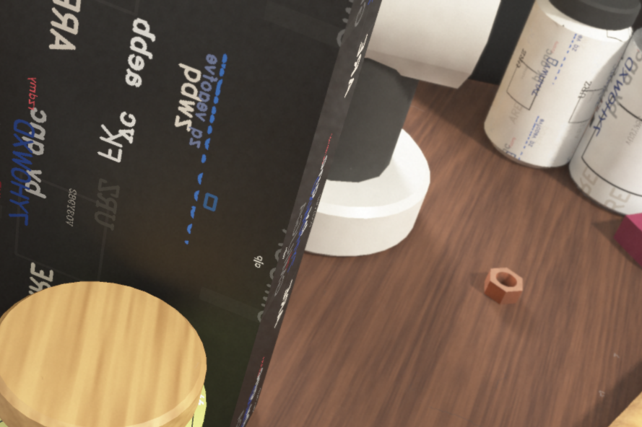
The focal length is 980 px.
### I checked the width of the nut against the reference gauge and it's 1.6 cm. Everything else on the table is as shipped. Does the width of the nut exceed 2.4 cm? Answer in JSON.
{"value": false}

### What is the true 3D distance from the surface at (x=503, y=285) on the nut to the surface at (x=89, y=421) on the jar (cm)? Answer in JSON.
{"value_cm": 23.4}

